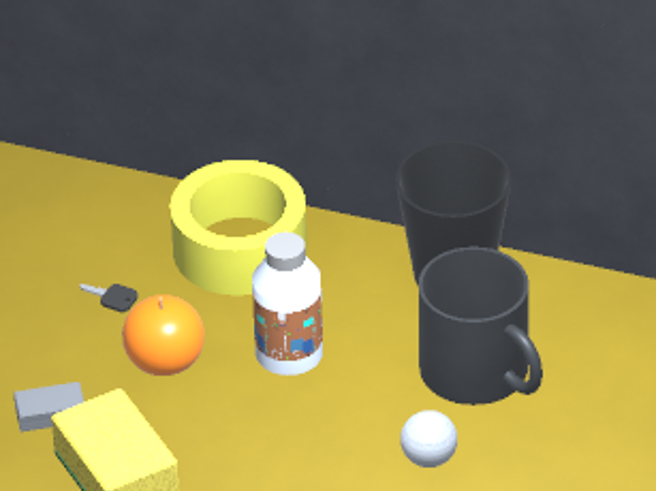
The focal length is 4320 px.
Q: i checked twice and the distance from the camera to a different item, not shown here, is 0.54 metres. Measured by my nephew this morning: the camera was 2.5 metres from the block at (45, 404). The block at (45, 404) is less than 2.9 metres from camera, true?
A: yes
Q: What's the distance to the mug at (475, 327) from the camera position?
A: The camera is 2.5 metres from the mug at (475, 327).
